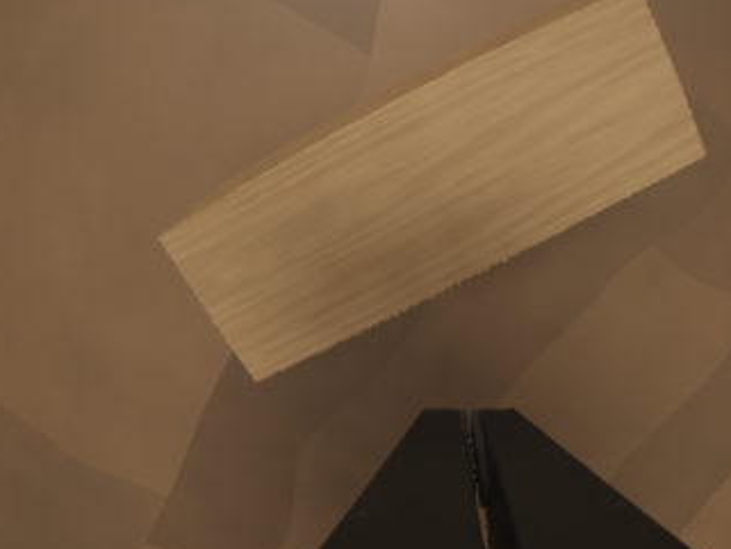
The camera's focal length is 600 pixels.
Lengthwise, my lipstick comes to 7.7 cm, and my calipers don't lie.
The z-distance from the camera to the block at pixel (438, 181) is 11.1 cm.
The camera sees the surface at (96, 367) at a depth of 19.3 cm.
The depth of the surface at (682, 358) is 18.3 cm.
